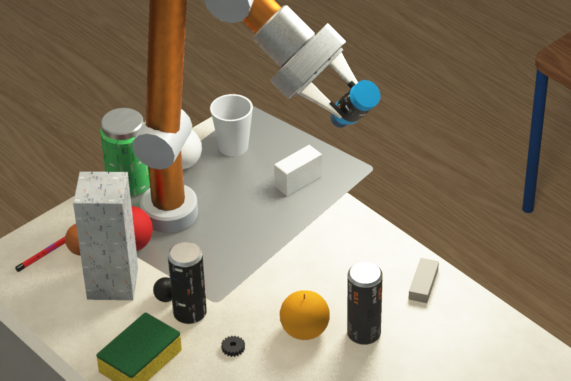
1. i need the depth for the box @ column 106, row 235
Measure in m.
2.49 m.
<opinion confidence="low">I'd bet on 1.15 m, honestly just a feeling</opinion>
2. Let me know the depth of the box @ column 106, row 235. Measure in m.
2.49 m.
